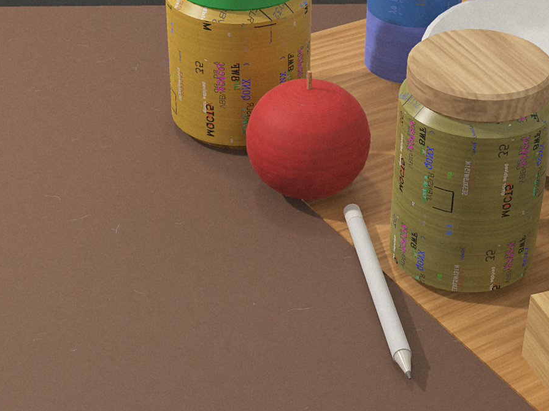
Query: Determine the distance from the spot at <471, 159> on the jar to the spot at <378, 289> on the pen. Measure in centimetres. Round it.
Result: 8 cm
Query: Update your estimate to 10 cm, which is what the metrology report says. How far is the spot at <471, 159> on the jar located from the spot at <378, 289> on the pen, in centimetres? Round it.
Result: 10 cm
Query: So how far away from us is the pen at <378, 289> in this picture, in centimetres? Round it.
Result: 72 cm
